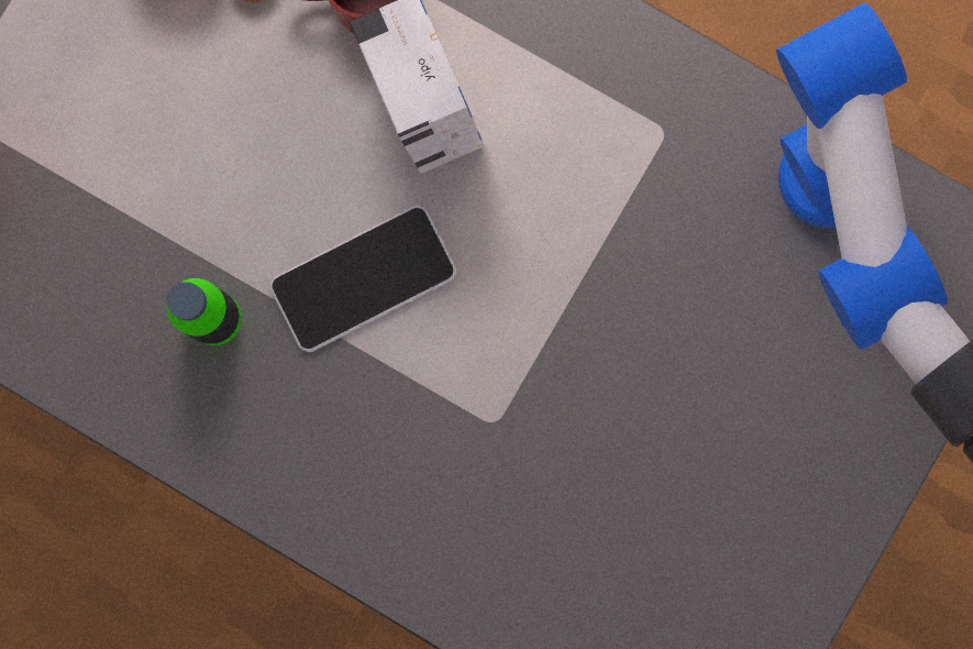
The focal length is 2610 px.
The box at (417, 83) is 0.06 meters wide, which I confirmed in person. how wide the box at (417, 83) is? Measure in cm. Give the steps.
Actual size ≈ 6.0 cm (your figure)
No estimate is needed, so the answer is 6.0 cm.
